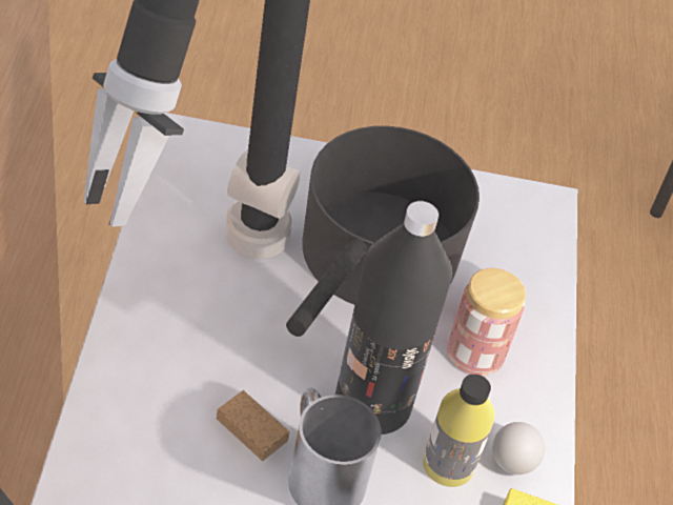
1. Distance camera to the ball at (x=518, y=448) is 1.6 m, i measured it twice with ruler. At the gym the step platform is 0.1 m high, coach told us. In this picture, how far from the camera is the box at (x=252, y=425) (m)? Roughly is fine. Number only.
1.6
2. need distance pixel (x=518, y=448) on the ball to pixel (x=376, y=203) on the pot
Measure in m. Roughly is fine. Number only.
0.5
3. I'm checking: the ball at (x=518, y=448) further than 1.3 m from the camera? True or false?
true
